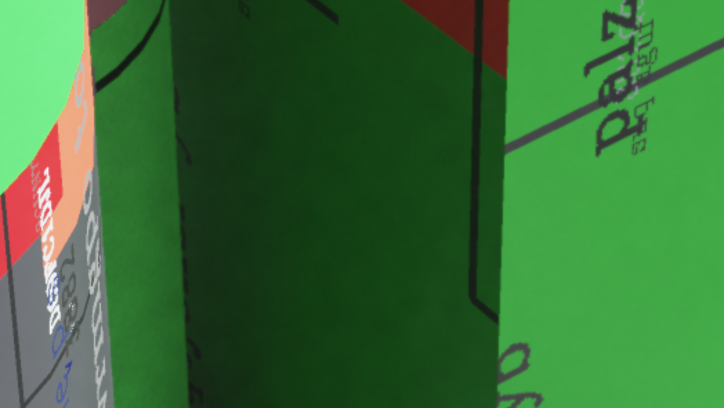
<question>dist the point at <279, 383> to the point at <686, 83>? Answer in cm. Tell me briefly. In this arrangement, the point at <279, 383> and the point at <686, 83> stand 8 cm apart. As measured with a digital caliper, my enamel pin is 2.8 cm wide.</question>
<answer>Straight line: 8 centimetres.</answer>
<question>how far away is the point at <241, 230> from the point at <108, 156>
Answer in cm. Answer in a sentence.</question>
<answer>It comes to 5.2 centimetres.</answer>
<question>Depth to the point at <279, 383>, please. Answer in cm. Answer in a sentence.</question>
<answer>It's 42.8 centimetres away.</answer>
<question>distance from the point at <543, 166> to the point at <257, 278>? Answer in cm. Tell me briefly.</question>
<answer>6.6 centimetres</answer>
